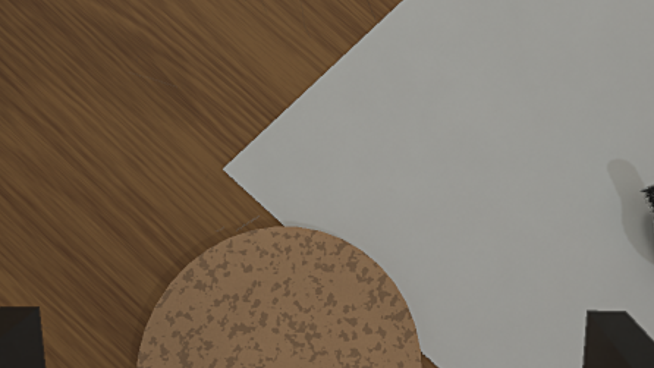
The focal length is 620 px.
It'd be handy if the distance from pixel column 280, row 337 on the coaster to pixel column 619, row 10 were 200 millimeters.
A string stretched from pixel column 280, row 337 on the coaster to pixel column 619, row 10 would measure 223 millimeters.
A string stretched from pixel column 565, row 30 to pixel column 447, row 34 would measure 59 millimeters.
